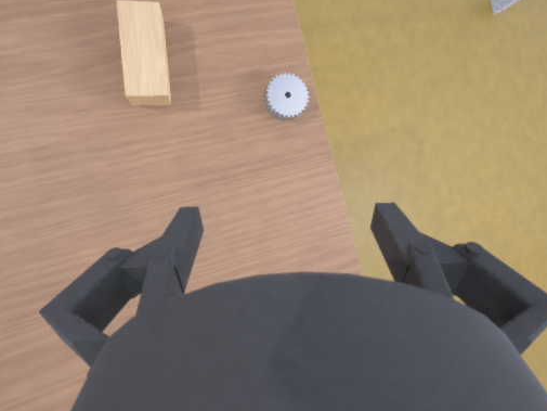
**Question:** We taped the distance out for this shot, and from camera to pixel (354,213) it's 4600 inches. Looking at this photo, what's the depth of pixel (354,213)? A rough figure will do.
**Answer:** That 4600 inches doesn't fit this picture. I'd estimate 53 inches.

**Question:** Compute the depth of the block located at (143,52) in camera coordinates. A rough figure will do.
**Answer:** 9 inches

